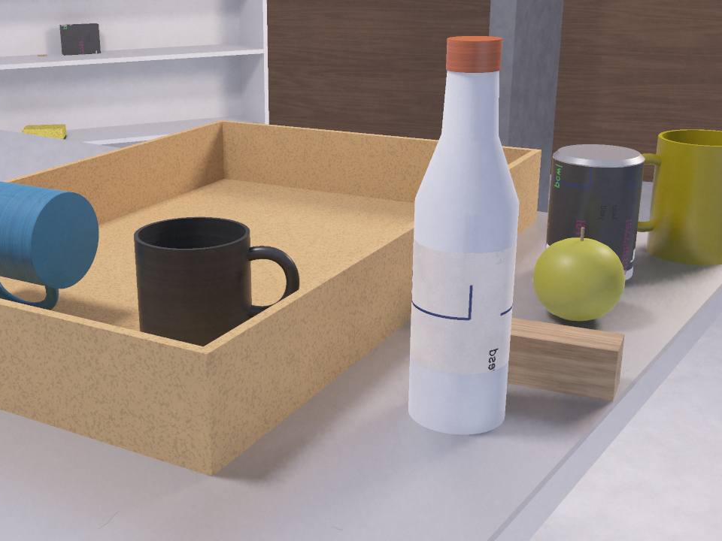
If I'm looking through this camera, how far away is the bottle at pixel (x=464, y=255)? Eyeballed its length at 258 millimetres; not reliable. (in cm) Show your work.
Physical size ≈ 23.3 cm
Endpoints: (458, 433), (472, 36)
Size in pixels = √((472 − 458)² + (433 − 36)²) = 397 px
Focal length ≈ 970 px
Depth = focal length × physical size / size in pixels = 970 × 23.3 / 397 = 56.9 cm
